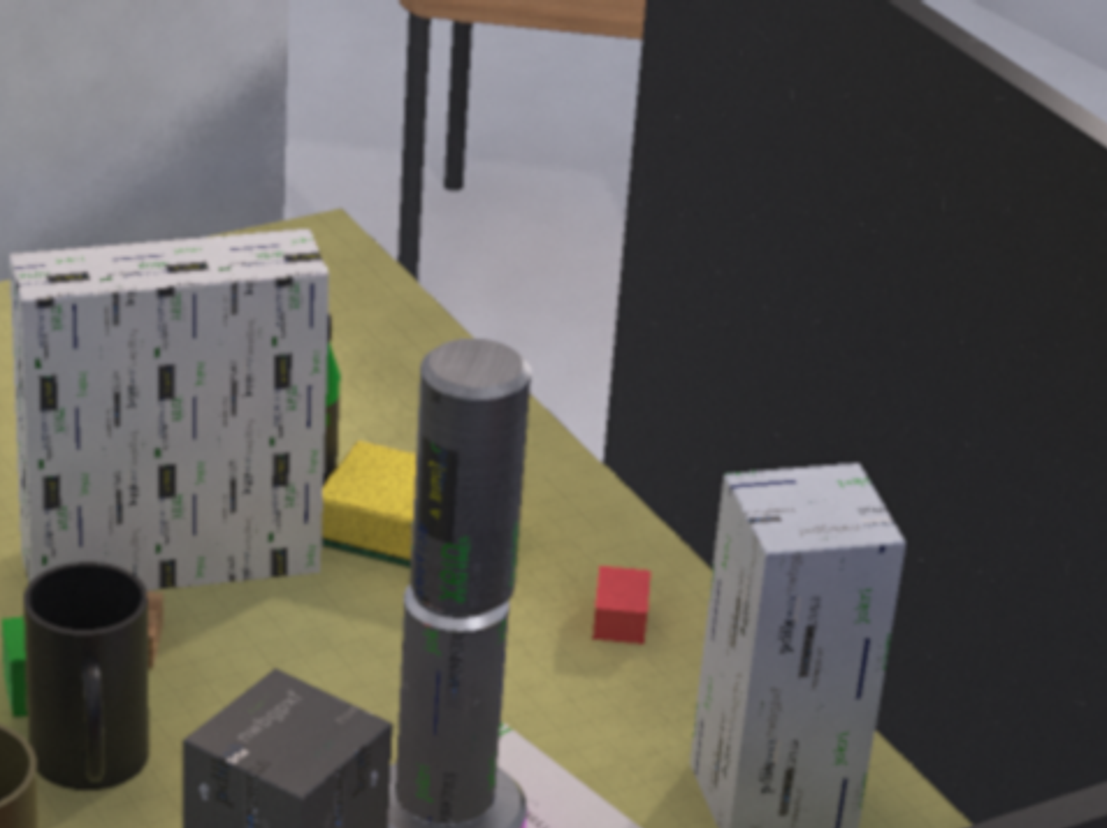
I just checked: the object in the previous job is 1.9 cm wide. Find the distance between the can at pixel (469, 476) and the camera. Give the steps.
Actual span ≈ 5.3 cm
Endpoints: (415, 473), (524, 481)
Apparent span = √((524 − 415)² + (481 − 473)²) = 109 px
Focal length ≈ 3020 px
Depth = focal length × actual span ÷ apparent span = 3020 × 5.3 ÷ 109 = 146.8 cm
